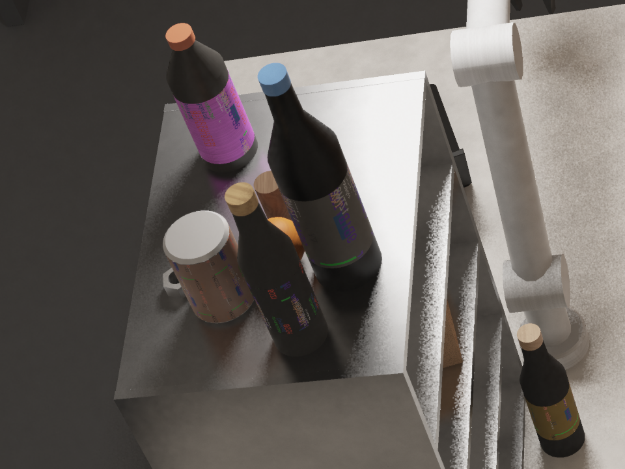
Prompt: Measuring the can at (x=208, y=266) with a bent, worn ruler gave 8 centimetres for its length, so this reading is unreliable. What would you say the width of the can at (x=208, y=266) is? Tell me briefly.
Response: The can at (x=208, y=266): about 7 centimetres.

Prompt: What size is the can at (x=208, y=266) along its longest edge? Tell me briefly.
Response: 13 centimetres.

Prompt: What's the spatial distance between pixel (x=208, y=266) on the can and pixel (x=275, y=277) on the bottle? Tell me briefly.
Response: Roughly 11 centimetres.

